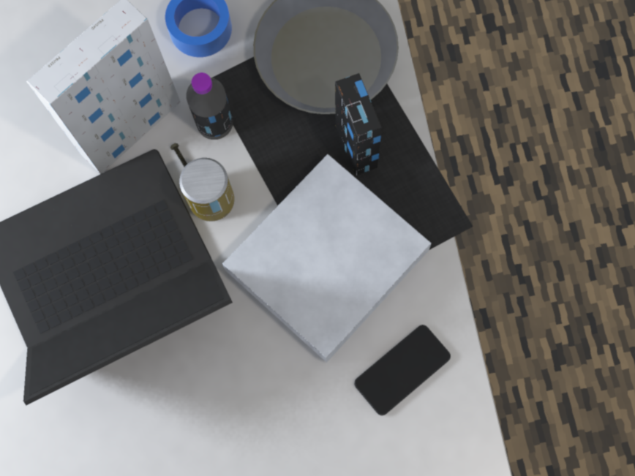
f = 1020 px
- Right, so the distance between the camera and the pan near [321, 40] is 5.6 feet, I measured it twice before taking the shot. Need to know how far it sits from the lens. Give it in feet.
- 5.6 feet
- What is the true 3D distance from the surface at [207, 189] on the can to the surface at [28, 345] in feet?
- ~1.2 feet
